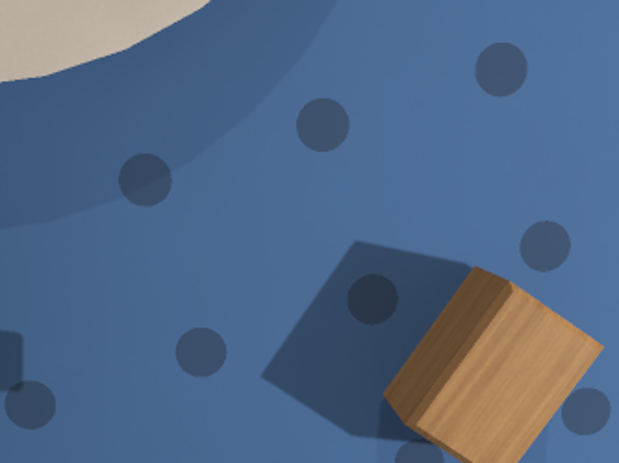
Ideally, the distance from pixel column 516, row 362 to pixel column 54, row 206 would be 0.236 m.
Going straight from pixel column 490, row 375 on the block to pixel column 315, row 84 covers 0.071 m.
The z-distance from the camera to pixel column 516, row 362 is 0.168 m.
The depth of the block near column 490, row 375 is 0.168 m.
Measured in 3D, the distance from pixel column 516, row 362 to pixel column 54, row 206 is 0.103 m.
